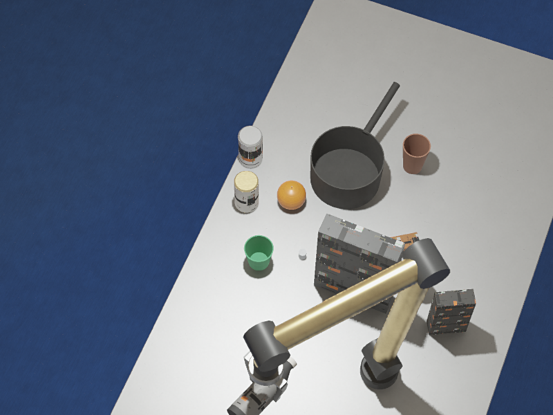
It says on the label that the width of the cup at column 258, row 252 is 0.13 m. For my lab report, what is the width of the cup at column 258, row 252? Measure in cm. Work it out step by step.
Physical size = 13.0 cm (your figure)
No estimate is needed, so the answer is 13.0 cm.
